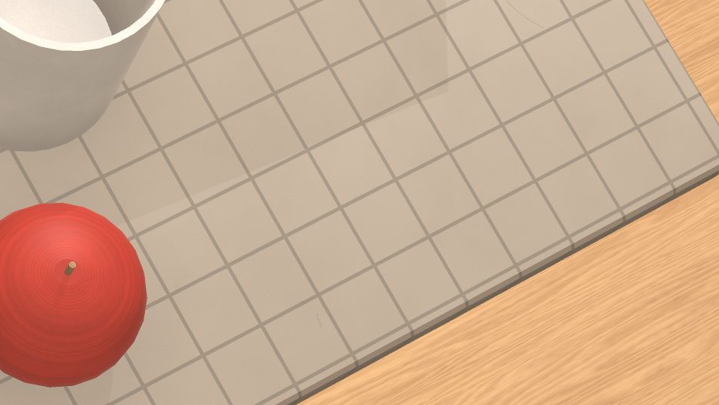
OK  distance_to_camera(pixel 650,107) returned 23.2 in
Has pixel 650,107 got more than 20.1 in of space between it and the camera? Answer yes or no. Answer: Yes
